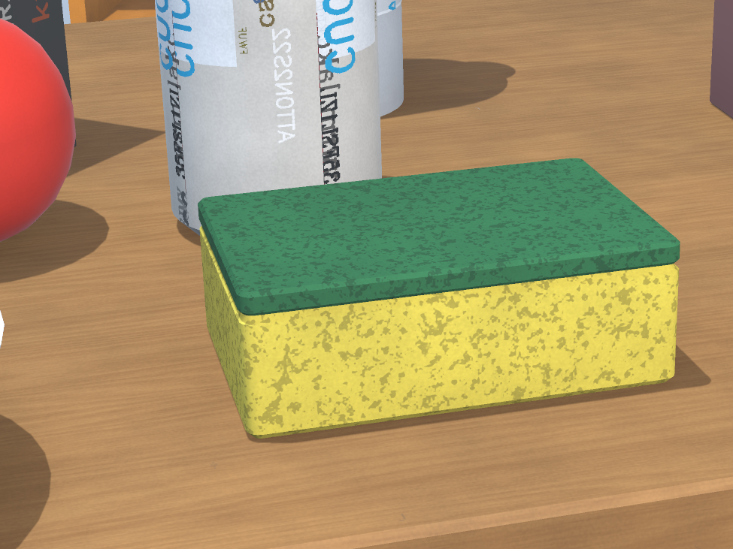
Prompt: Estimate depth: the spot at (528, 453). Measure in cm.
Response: 38

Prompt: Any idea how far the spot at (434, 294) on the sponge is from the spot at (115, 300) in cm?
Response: 12.4

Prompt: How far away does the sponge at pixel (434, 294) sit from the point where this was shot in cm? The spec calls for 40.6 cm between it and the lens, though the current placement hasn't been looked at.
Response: 38.8

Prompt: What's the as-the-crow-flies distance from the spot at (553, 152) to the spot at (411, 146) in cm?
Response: 5.2

